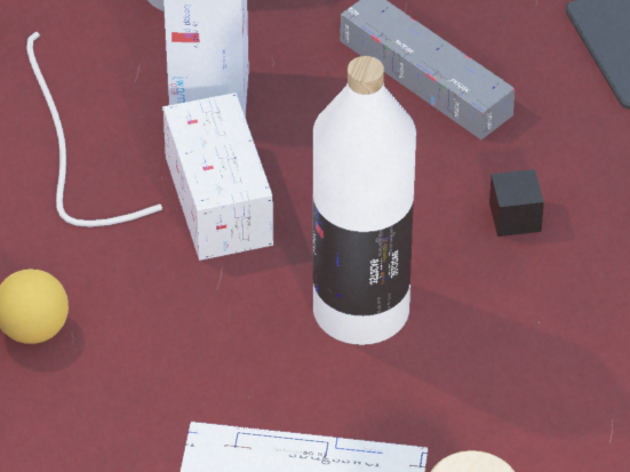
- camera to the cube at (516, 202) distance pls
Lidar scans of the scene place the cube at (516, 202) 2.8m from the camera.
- 2.8m
